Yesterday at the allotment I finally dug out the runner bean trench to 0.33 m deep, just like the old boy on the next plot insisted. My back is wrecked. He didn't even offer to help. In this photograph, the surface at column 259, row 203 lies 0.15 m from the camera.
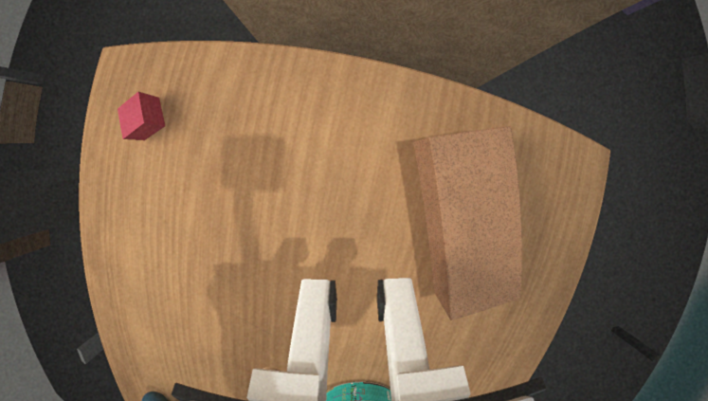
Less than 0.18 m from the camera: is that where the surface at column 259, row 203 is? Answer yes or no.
yes
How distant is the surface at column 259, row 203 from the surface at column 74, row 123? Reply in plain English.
Going straight from the surface at column 74, row 123 to the surface at column 259, row 203 covers 1.53 m.
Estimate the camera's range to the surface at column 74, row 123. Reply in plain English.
Seen from the camera, the surface at column 74, row 123 lies at a depth of 0.78 m.
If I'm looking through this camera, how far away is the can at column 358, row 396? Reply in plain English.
The camera is separated from the can at column 358, row 396 by 0.15 m.
